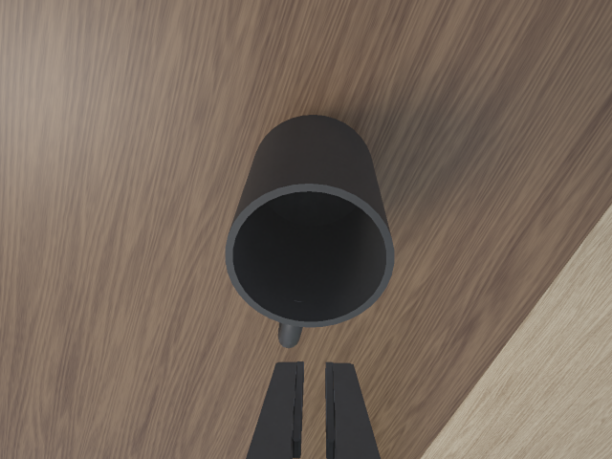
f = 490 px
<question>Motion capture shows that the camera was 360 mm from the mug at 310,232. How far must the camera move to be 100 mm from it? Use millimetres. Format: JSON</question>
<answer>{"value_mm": 260}</answer>
